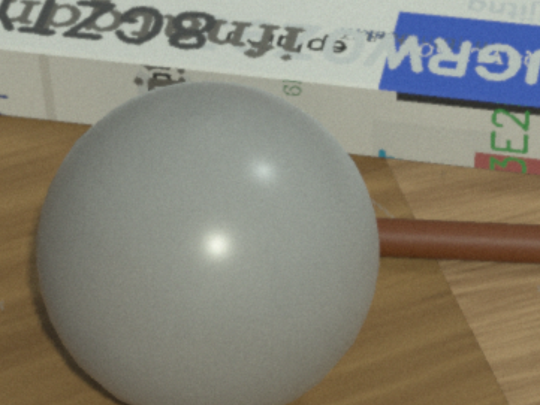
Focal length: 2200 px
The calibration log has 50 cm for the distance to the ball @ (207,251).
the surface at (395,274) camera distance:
59 cm
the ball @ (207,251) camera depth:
50 cm
